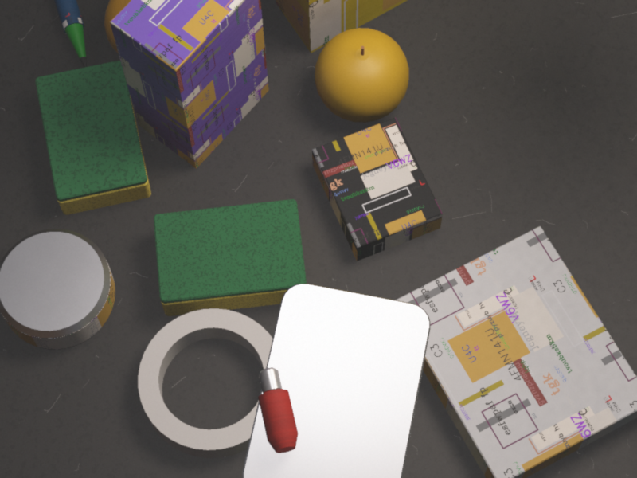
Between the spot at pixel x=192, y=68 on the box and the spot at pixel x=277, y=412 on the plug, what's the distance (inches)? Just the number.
13.1

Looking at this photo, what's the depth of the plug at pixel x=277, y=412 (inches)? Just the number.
31.5

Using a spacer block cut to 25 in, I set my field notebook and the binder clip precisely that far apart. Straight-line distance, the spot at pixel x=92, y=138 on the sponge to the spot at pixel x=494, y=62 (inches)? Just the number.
12.7

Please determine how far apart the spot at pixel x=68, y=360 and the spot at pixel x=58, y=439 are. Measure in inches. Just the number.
2.3

